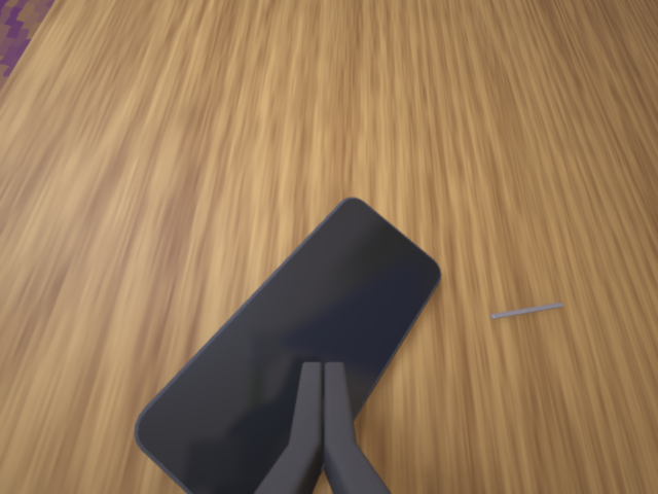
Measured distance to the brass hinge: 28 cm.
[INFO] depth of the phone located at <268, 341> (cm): 13.1
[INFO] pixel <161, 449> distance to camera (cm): 11
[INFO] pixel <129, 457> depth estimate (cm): 11.3
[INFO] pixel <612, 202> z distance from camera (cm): 23
